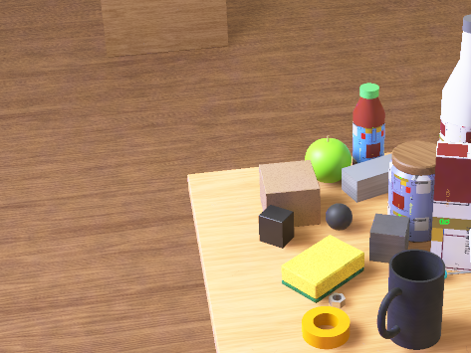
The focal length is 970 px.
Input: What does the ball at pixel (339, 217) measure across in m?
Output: 0.04 m.
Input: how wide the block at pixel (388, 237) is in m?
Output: 0.05 m.
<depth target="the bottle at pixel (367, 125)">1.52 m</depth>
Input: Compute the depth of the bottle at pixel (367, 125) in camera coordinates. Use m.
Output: 1.52 m.
